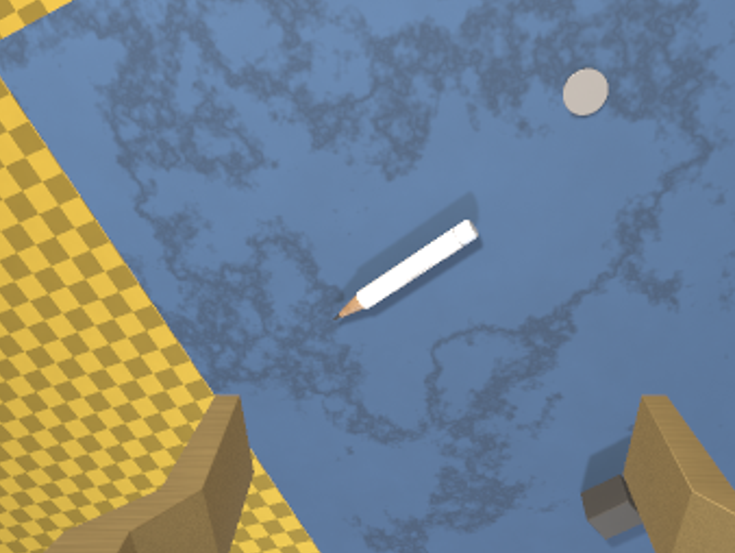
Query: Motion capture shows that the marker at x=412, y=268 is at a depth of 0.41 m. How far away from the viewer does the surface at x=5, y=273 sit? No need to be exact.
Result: 1.49 m
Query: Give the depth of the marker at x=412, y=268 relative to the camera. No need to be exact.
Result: 0.41 m
